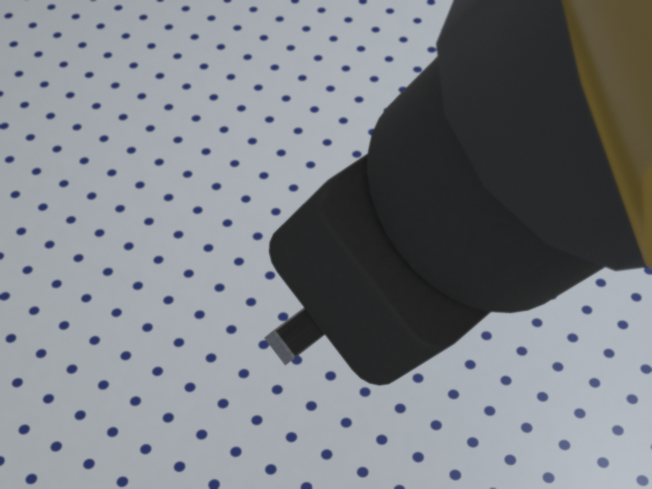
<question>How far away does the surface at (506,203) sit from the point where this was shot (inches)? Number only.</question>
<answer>9.4</answer>
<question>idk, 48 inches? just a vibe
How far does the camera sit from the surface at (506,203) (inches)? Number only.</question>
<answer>9.4</answer>
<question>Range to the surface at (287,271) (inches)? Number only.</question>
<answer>11.6</answer>
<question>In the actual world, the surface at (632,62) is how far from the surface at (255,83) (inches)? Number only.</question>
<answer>77.4</answer>
